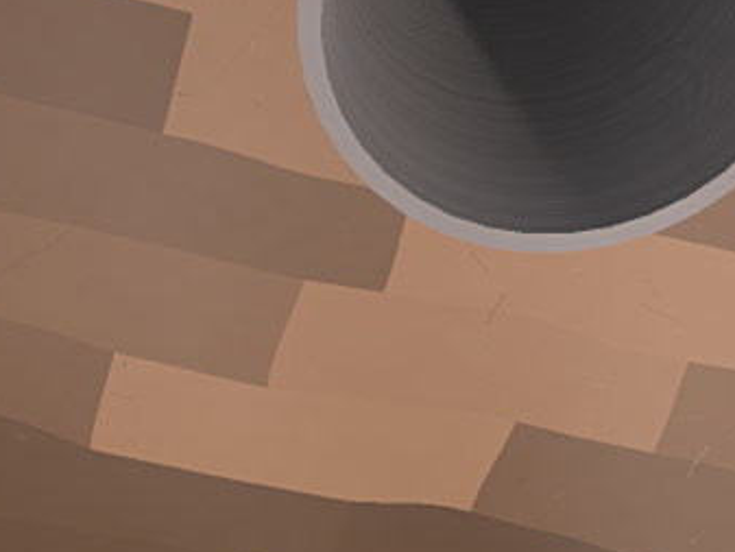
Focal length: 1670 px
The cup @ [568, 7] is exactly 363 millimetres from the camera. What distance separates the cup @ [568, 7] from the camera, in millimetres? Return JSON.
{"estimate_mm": 363}
